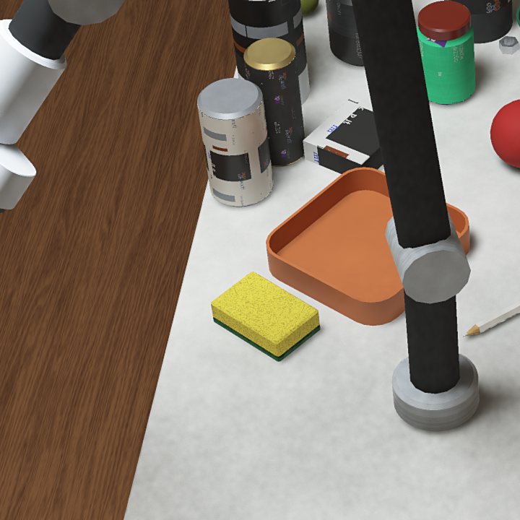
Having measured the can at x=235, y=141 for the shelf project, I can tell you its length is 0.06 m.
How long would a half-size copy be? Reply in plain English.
Going by the figure you gave, it's 0.03 m.

